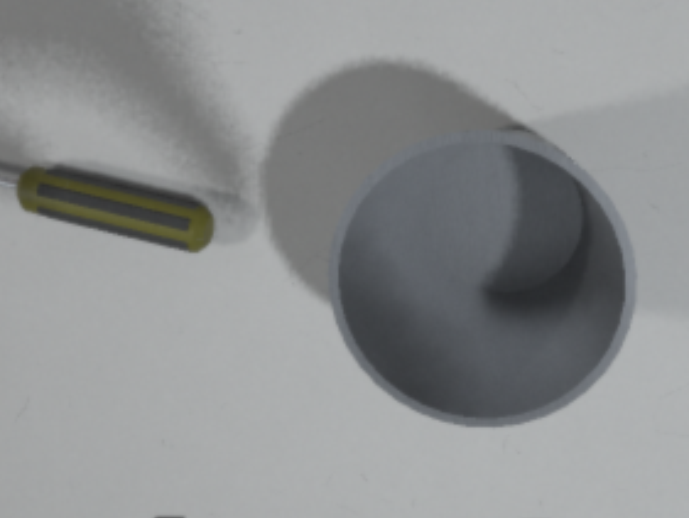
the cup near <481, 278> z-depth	0.371 m
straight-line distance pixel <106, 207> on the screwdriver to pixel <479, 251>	0.136 m
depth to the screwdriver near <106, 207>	0.381 m
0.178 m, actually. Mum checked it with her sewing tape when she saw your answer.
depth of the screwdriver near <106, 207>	0.178 m
